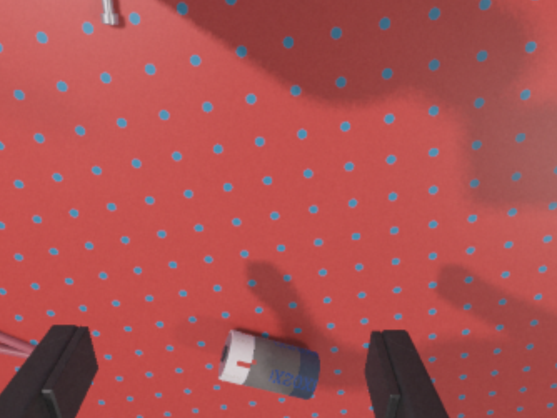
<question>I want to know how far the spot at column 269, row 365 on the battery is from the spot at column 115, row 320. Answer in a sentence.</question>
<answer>The vector from the spot at column 269, row 365 on the battery to the spot at column 115, row 320 has a length of 8.8 centimetres.</answer>
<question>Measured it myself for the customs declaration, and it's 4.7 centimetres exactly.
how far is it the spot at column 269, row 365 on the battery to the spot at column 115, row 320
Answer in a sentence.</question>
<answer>Between the spot at column 269, row 365 on the battery and the spot at column 115, row 320, the distance is 4.7 centimetres.</answer>
